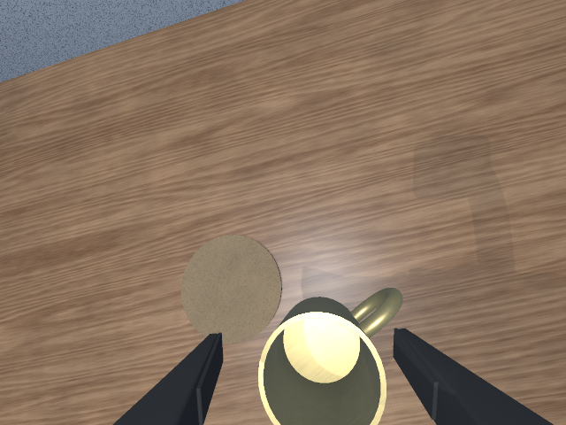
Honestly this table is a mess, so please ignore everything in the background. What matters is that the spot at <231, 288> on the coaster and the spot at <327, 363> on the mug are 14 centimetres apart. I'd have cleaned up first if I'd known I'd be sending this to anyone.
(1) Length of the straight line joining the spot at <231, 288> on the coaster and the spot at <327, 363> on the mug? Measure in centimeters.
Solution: 14 centimetres
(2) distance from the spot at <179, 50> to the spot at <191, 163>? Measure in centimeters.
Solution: 20.4 centimetres
